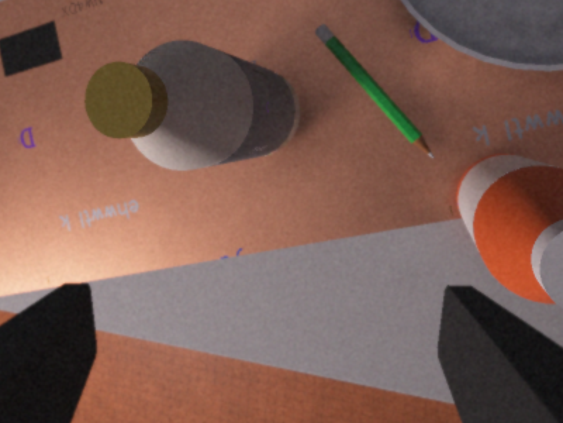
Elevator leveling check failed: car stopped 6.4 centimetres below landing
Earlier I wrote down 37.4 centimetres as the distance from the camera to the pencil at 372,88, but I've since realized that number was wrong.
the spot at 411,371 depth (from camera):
37.2 centimetres
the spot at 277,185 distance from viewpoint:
37.4 centimetres
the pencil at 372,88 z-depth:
33.8 centimetres
